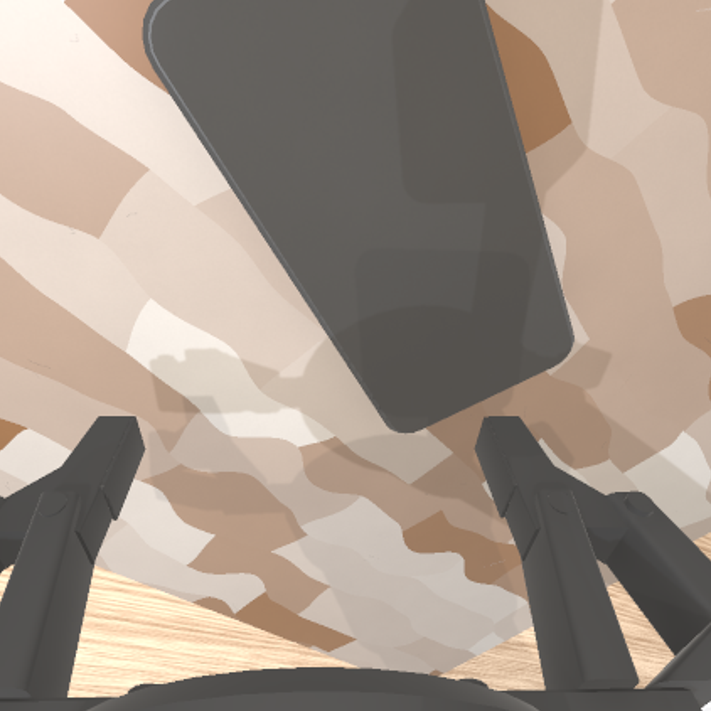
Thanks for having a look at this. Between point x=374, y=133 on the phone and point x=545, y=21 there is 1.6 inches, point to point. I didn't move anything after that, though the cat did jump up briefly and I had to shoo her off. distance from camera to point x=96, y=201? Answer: approx. 3.5 inches
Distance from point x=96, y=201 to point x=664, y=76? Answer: approx. 4.9 inches
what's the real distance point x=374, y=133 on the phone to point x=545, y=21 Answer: 1.6 inches
